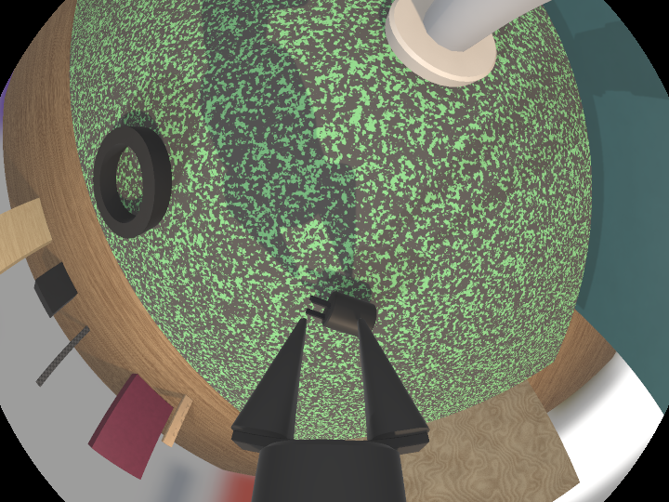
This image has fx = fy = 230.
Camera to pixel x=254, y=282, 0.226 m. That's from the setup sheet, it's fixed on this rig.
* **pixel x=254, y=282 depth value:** 0.226 m
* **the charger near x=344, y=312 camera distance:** 0.198 m
